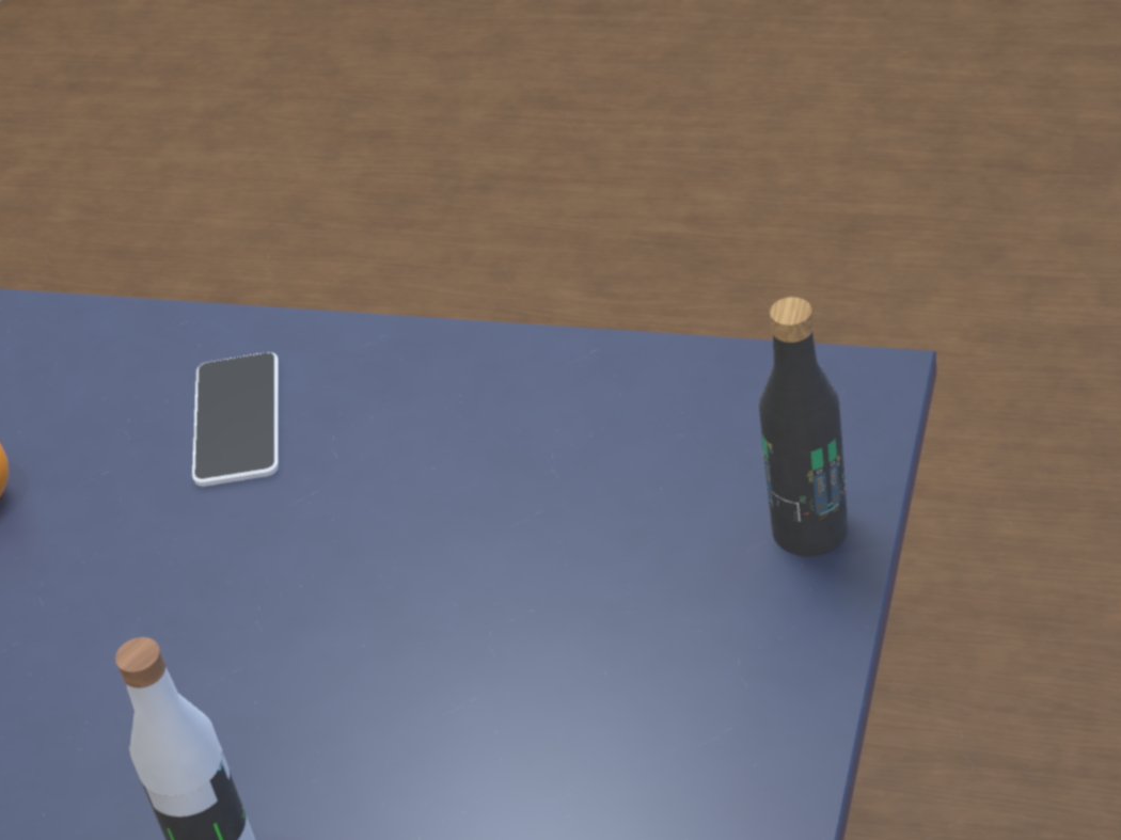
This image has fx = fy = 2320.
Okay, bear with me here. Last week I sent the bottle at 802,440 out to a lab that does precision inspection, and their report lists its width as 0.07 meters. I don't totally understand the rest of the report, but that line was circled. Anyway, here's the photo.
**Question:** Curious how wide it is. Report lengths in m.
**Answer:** 0.07

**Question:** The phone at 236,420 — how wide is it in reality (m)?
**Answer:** 0.09

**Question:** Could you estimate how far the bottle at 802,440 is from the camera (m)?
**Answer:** 2.07

